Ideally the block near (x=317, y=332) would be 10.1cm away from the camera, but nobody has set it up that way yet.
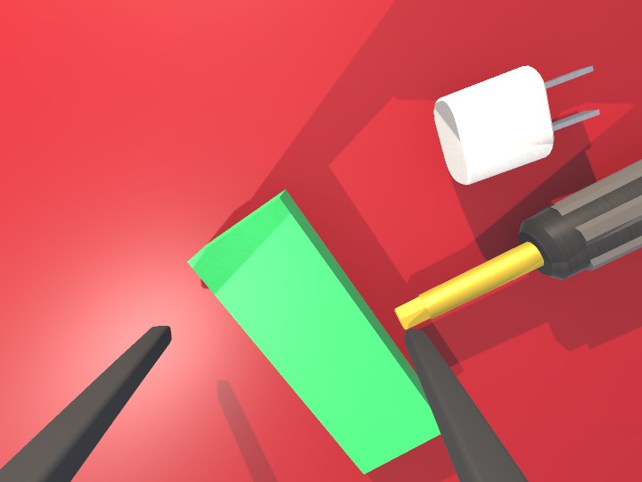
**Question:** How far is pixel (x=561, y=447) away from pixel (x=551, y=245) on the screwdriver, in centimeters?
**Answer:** 10.8

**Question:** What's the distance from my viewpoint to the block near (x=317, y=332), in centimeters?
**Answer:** 11.8

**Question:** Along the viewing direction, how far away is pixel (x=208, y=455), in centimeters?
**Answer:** 15.6

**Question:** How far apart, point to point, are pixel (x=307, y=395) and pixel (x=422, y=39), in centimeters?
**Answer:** 12.5

